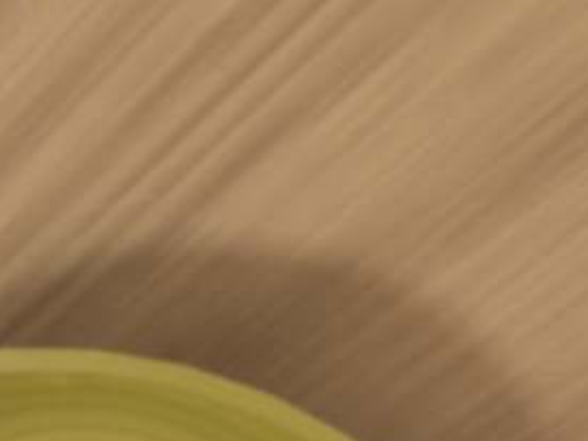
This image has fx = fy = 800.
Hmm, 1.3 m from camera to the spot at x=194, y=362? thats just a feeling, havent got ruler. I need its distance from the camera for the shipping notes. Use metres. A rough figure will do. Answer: 0.13 m.
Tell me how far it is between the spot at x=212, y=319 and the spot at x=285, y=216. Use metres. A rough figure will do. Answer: That's roughly 0.02 m.
